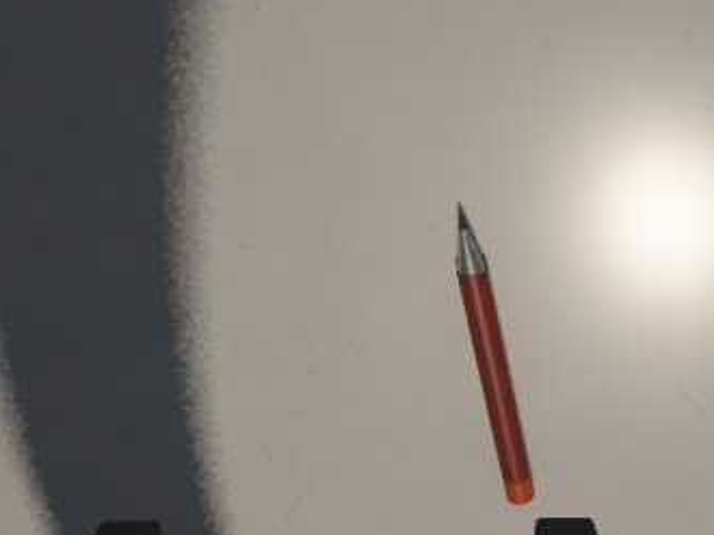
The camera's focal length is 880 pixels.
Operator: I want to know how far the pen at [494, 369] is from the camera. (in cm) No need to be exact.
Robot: 25 centimetres
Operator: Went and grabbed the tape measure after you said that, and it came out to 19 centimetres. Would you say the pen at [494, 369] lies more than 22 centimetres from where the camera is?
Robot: No
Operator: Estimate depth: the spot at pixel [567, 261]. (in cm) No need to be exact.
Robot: 18 centimetres
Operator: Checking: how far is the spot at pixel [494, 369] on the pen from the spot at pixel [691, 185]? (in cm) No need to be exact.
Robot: 6 centimetres
